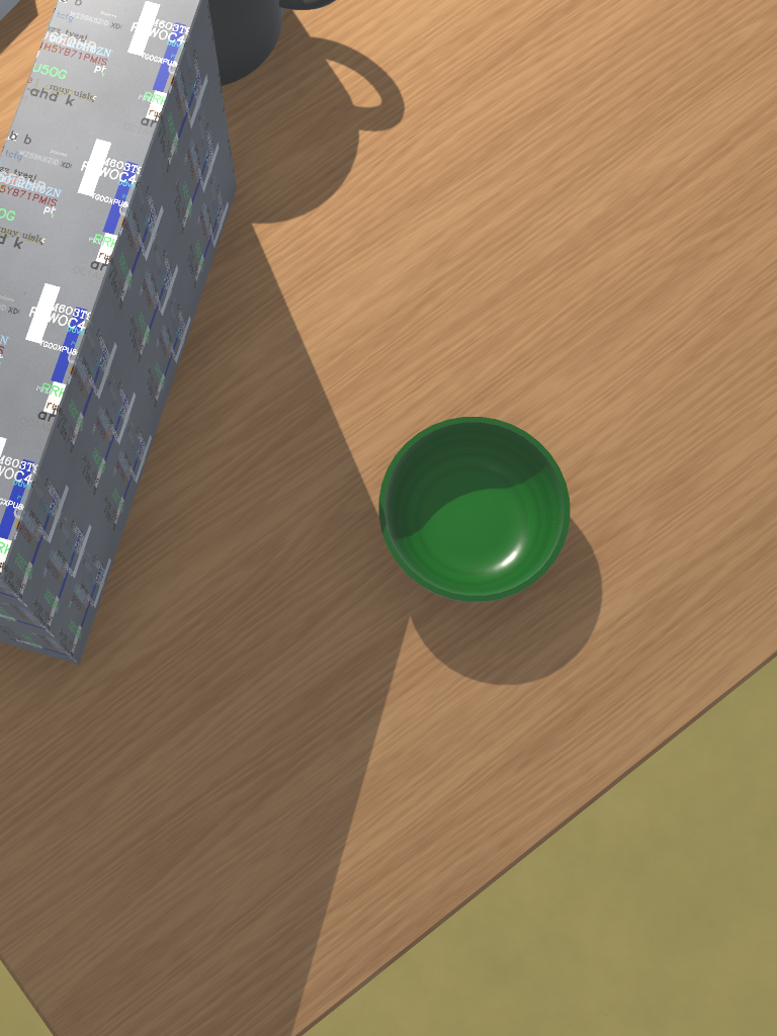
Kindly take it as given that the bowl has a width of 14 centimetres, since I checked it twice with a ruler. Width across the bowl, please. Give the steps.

Physical size ~ 14.0 cm (your figure)
No estimate is needed, so the answer is 14.0 cm.
